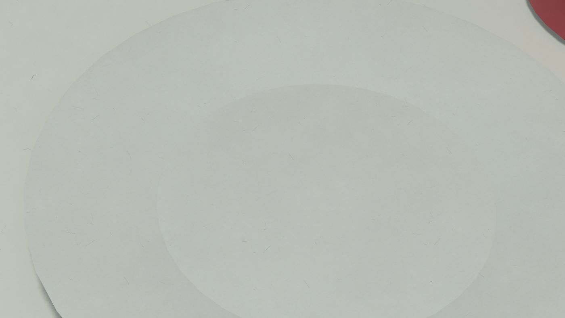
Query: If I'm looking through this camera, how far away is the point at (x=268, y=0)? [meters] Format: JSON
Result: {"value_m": 0.523}
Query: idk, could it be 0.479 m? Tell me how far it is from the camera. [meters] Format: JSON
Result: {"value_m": 0.523}
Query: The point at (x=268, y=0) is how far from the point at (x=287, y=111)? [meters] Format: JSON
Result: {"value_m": 0.063}
